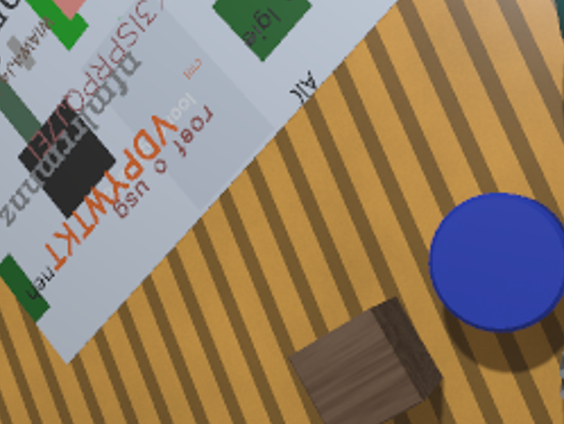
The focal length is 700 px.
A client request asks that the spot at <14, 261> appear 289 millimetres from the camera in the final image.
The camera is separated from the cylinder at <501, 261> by 157 millimetres.
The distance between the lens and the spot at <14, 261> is 244 millimetres.
